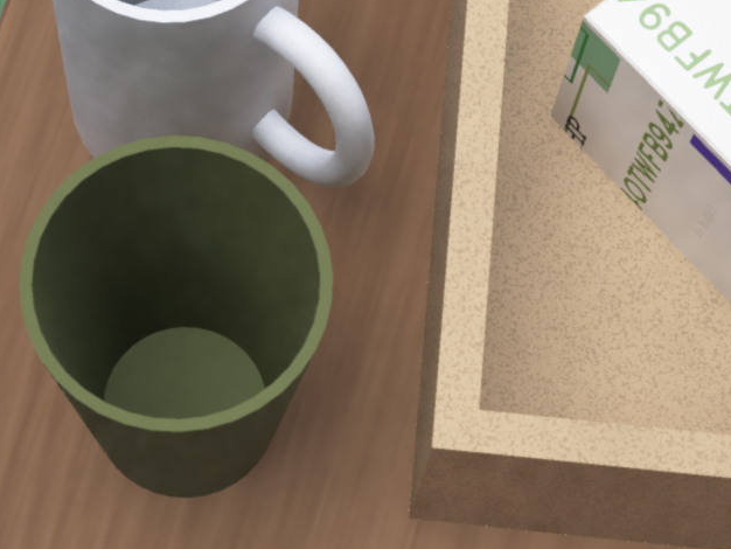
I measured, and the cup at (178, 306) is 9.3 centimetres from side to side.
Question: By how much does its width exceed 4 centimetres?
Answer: That would be 5.3 centimetres.

